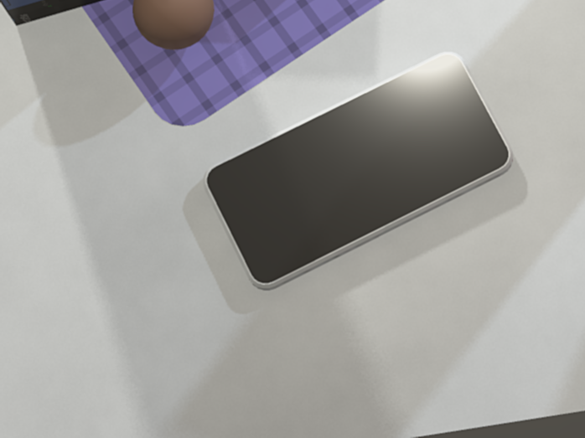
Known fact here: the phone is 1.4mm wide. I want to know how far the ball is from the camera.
1064mm
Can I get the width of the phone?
That 1.4mm doesn't fit this picture. I'd estimate 69mm.
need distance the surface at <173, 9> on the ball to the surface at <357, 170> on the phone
118mm
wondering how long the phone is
141mm
